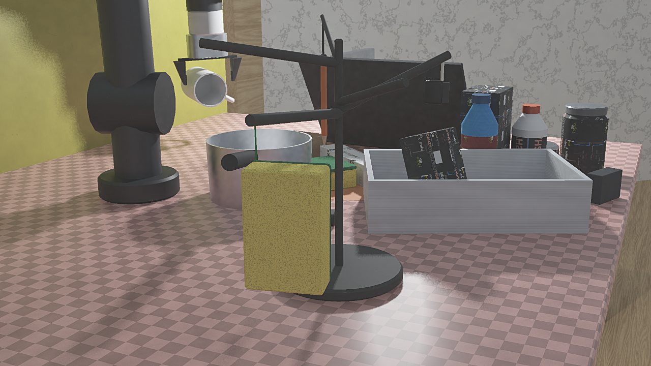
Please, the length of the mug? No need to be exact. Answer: about 11 centimetres
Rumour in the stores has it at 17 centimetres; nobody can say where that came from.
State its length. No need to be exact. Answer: about 11 centimetres
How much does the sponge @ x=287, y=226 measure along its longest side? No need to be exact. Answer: about 12 centimetres
